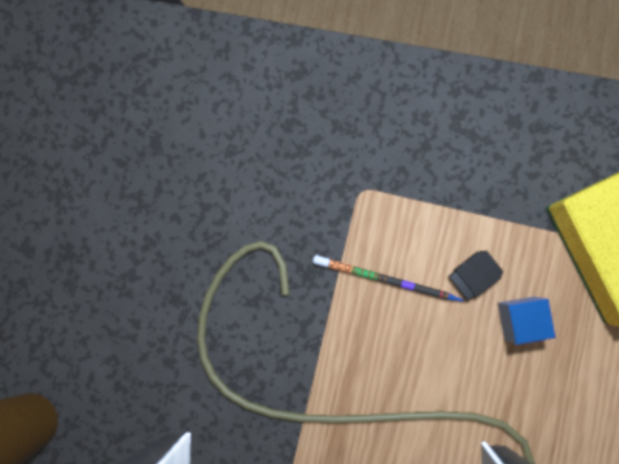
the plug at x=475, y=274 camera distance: 37.8 centimeters
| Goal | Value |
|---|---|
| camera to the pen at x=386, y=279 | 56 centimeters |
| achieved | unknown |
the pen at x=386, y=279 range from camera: 39 centimeters
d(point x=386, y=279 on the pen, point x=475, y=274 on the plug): 7.7 centimeters
